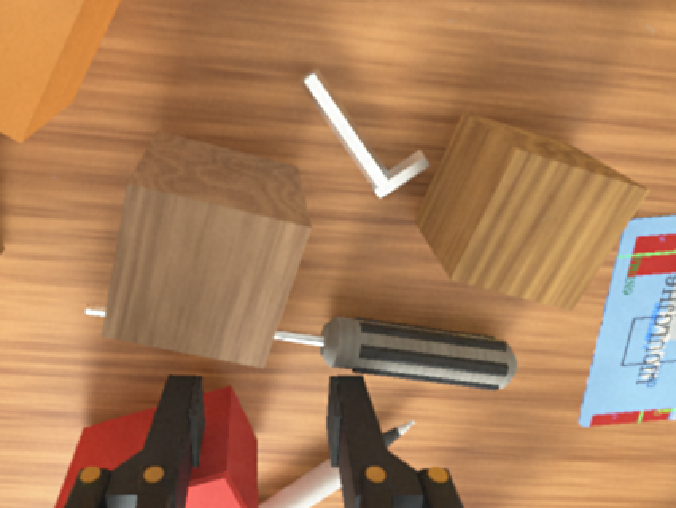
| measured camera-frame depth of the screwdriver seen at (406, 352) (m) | 0.17 |
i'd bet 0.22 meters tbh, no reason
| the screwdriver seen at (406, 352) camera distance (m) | 0.17 |
